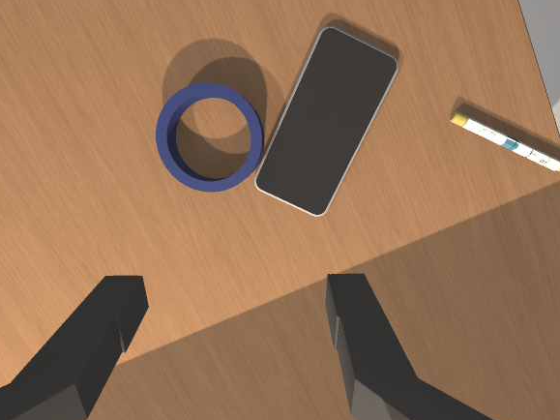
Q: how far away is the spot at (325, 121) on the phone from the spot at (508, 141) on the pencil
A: around 166 mm
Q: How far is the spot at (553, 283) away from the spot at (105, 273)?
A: around 461 mm
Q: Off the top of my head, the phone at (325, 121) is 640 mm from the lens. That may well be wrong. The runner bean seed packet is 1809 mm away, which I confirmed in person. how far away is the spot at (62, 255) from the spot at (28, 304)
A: around 72 mm
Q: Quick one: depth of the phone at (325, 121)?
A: around 318 mm
